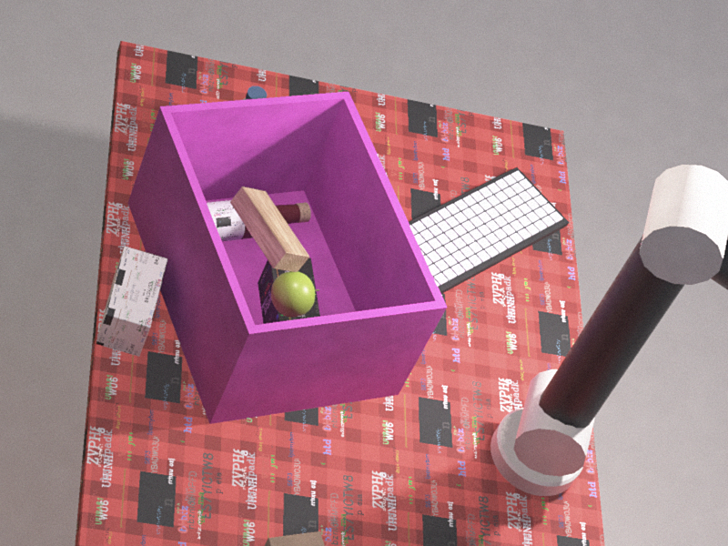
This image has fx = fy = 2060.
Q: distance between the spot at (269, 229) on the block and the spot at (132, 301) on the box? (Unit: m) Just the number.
0.22
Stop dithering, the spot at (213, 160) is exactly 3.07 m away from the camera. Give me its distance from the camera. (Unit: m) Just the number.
3.07
